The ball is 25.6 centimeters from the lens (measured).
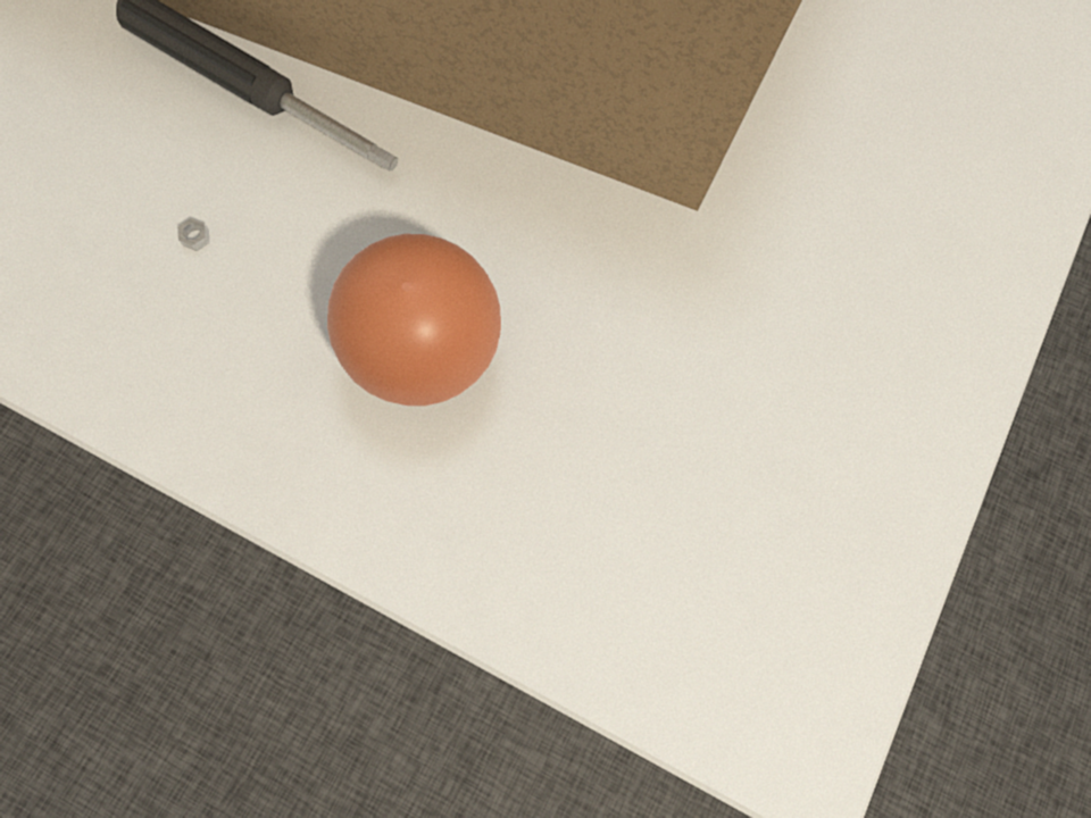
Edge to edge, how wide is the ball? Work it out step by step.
Depth ≈ 25.6 cm (from the question)
Opposite edges: (327, 319), (500, 319)
Span in the image = 500 - 327 = 173 px
Focal length ≈ 820 px
Physical span = depth × span in the image / focal length = 25.6 × 173 / 820 = 5.4 cm
